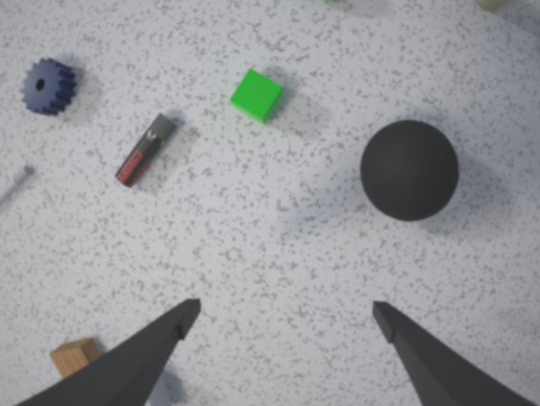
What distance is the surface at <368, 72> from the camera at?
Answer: Approximately 20.5 cm.
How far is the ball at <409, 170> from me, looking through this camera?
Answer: Approximately 15.5 cm.
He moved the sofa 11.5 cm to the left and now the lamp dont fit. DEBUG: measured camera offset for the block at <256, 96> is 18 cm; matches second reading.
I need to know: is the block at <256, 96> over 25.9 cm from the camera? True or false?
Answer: False.
